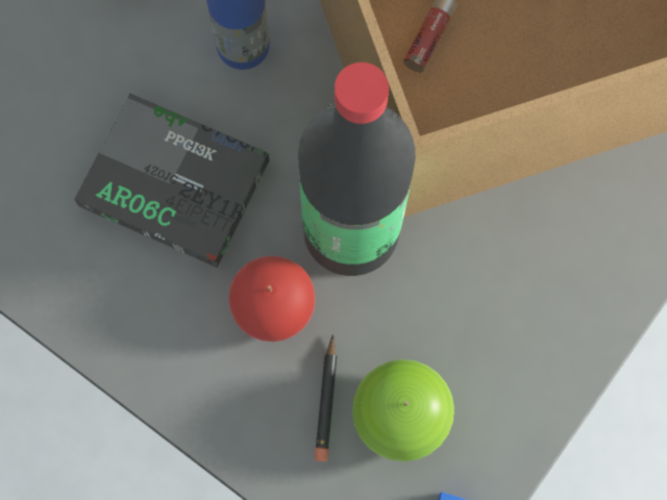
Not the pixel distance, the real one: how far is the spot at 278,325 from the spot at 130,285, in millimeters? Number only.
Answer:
134
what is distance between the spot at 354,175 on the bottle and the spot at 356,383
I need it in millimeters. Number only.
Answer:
238
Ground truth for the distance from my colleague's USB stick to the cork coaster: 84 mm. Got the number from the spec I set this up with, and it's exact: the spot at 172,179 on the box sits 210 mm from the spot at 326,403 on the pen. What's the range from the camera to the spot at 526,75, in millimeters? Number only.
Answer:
1009
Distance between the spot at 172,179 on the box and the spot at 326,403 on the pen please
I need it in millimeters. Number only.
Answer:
210
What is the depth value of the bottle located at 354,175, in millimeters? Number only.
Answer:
765
